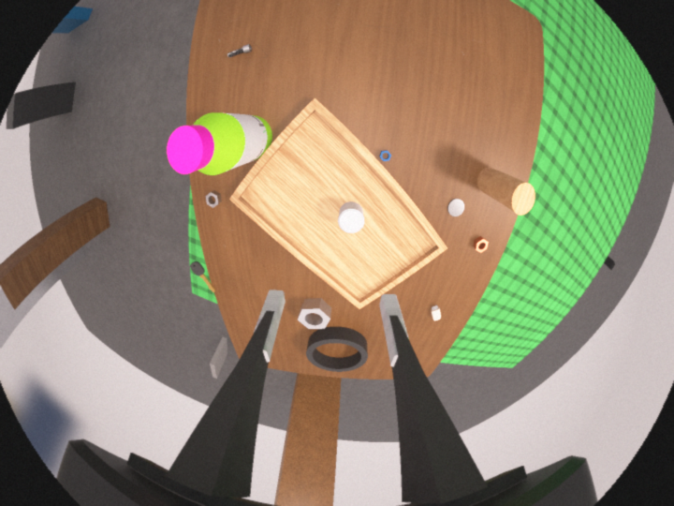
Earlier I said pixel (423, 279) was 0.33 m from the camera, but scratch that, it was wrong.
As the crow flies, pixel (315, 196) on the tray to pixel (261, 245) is 0.089 m.
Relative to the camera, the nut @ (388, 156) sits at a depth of 0.191 m.
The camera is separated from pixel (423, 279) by 0.266 m.
